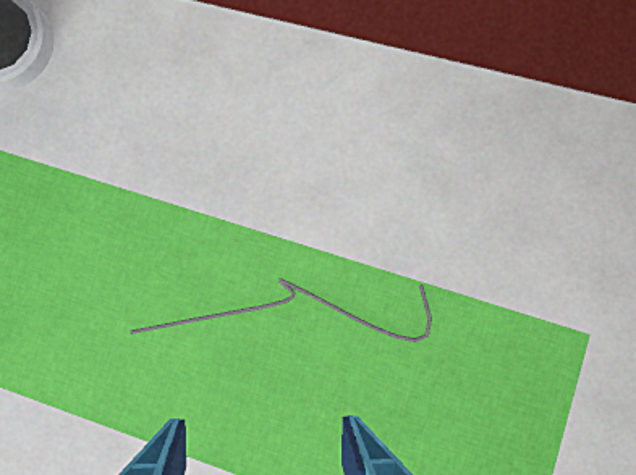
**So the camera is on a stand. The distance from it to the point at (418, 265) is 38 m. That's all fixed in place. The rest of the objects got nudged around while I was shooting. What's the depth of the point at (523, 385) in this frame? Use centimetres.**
38.4 cm.

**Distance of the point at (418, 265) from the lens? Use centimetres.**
38 m can't be right. It looks like about 38.5 cm.

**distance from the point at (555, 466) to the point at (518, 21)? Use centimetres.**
115 cm.

